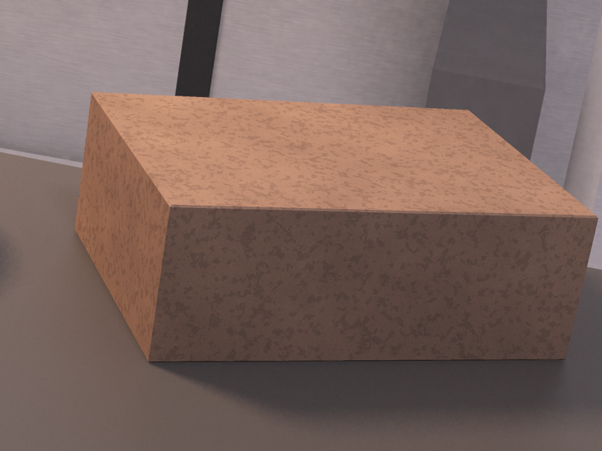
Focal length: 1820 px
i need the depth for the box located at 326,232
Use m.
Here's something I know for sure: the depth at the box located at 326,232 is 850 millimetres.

0.85 m

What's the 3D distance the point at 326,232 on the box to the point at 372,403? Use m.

0.082 m

